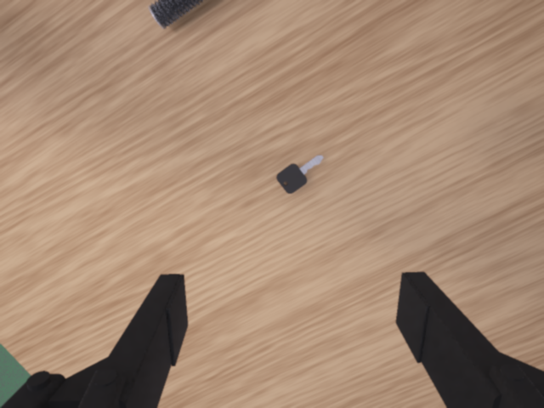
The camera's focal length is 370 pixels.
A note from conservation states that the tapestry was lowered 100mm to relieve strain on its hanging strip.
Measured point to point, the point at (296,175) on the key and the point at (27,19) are 256mm apart.
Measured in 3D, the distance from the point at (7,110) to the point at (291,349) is 356mm.
